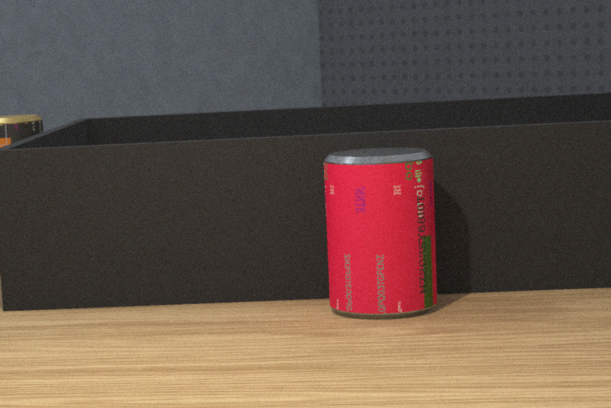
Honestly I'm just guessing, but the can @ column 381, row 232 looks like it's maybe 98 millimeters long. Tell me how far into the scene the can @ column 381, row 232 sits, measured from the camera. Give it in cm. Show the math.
Actual size: about 11.5 cm
Opposite edges: (378, 148), (383, 319)
Size in pixels = sqrt((383 - 378)^2 + (319 - 148)^2) = 171 px
Focal length: about 1350 px
Depth = focal length * actual size / size in pixels = 1350 * 11.5 / 171 = 90.8 cm
